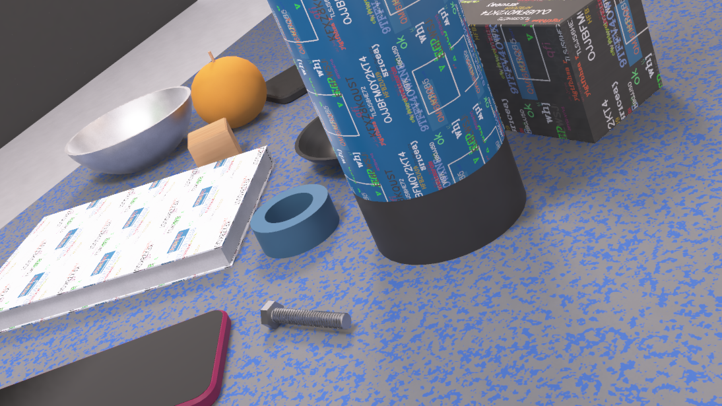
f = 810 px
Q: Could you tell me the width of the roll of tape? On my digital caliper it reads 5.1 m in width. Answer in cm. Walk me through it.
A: 5.1 m can't be right, so I'll go by the picture.
Depth ≈ 48.1 cm
Edges: (258, 240), (332, 202)
Size in pixels = sqrt((332 - 258)^2 + (240 - 202)^2) = 83 px
True size = depth * size in pixels / focal length = 48.1 * 83 / 810 = 4.9 cm
